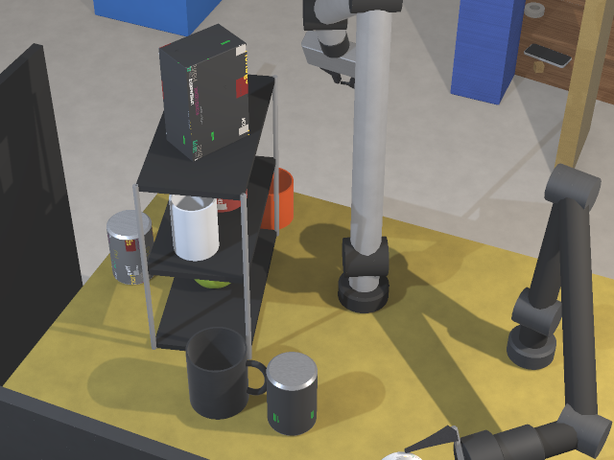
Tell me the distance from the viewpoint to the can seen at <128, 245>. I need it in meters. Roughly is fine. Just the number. 1.9
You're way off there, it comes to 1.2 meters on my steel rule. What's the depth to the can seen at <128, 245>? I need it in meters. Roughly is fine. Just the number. 1.2
